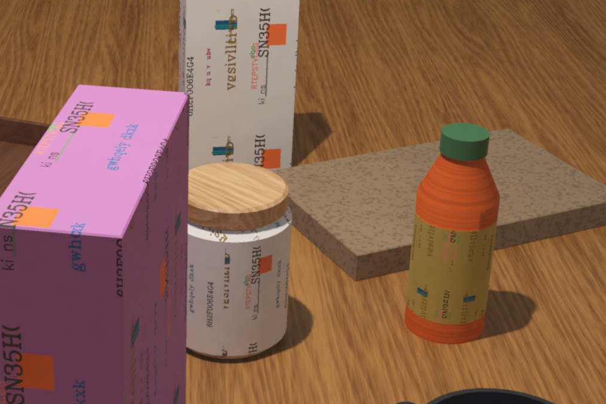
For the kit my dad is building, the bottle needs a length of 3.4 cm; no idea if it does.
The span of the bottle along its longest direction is 14.5 cm.
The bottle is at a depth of 80.3 cm.
